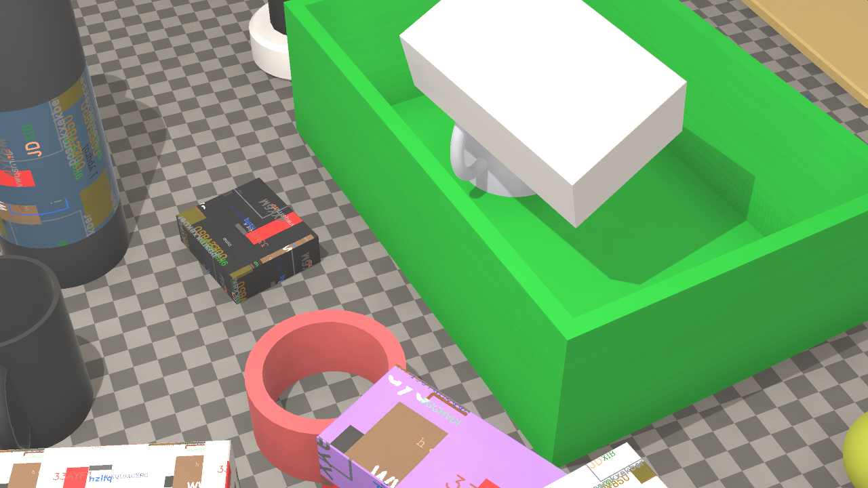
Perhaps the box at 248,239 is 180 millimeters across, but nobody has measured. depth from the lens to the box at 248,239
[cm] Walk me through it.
Real span ≈ 7.5 cm
Opposite edges: (200, 262), (296, 214)
Apparent span = sqrt((296 - 200)^2 + (262 - 214)^2) = 107 px
Focal length ≈ 1140 px
Depth = focal length * real span / apparent span = 1140 * 7.5 / 107 = 79.9 cm
